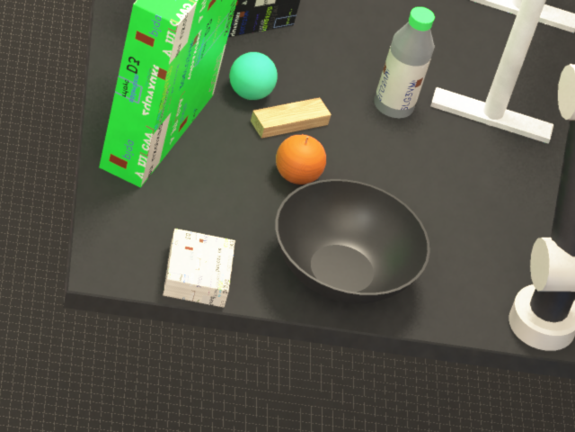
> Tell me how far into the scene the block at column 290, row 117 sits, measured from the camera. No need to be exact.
10 feet or so.
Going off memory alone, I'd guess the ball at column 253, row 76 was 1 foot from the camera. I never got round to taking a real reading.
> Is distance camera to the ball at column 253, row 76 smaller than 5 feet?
No.
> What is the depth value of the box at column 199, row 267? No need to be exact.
I'd say 9 feet.
